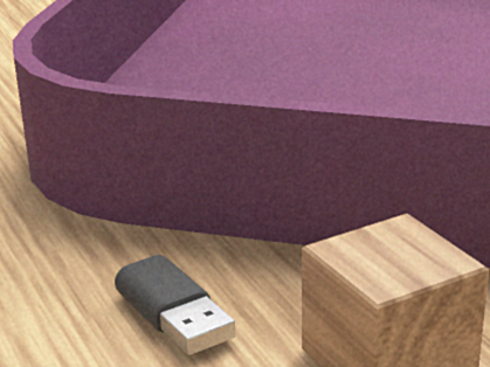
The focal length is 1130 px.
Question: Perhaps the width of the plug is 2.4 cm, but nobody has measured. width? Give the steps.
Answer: Depth ≈ 24.9 cm
Edges: (154, 326), (196, 284)
Span in the image = sqrt((196 - 154)^2 + (326 - 284)^2) = 59 px
Real span = depth * span in the image / focal length = 24.9 * 59 / 1130 = 1.3 cm
